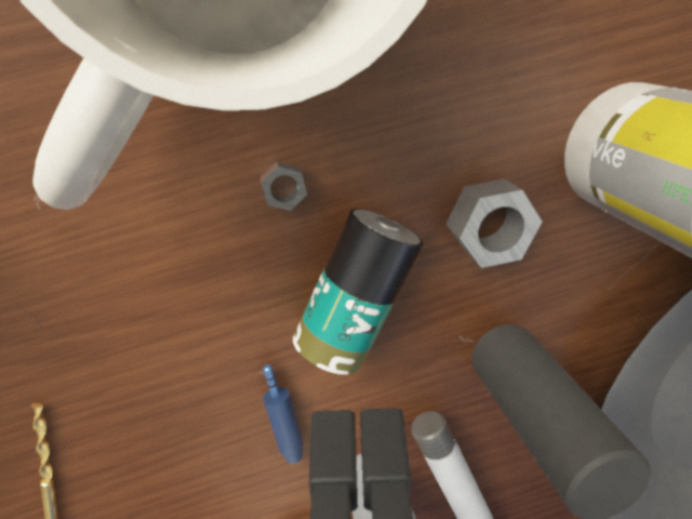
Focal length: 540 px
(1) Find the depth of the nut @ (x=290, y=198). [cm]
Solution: 17.4cm
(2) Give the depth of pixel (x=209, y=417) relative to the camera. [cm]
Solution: 20.8cm
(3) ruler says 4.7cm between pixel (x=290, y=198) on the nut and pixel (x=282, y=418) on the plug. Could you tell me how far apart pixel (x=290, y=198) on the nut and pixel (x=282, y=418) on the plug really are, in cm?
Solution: 4.7cm
